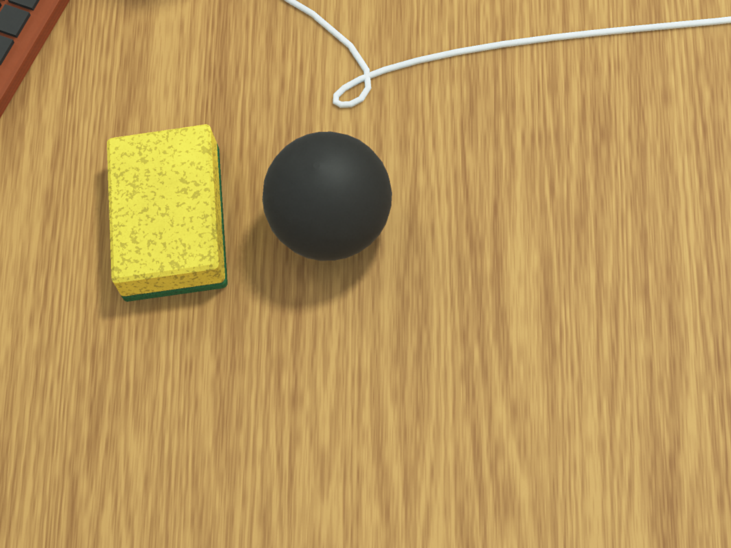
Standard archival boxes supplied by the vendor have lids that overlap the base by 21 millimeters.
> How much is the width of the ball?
65 millimeters
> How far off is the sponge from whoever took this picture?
1068 millimeters
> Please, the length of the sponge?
89 millimeters
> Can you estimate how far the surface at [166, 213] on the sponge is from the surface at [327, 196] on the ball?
99 millimeters
